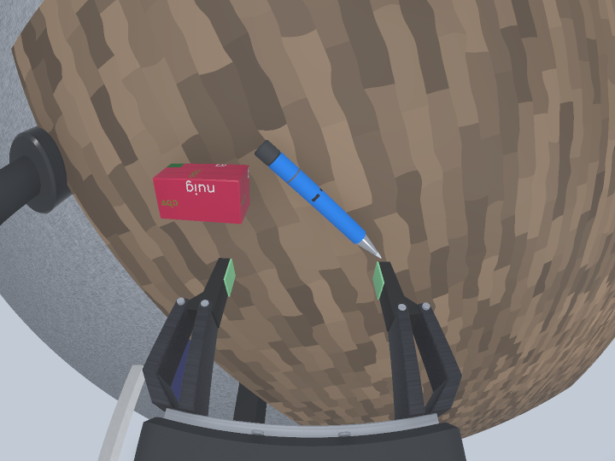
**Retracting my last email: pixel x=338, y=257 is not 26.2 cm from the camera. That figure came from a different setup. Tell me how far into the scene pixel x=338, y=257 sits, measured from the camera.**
22.4 cm.

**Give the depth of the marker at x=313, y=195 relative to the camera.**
17.9 cm.

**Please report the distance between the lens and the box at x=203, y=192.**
15.9 cm.

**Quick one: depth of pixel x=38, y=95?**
13.2 cm.

